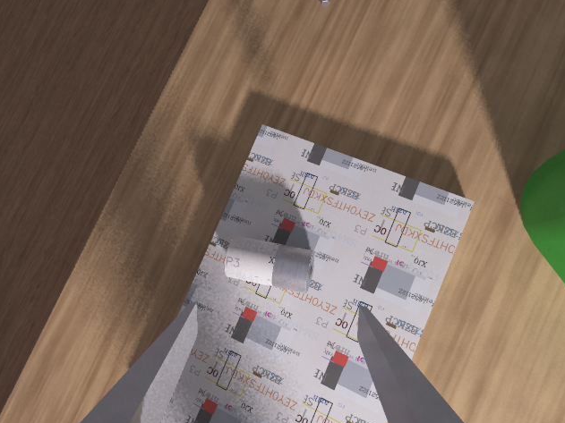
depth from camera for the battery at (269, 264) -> 8.5 inches.
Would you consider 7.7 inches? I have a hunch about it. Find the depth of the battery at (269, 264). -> 8.5 inches.
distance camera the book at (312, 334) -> 9.1 inches.
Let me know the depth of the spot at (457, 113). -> 9.7 inches.
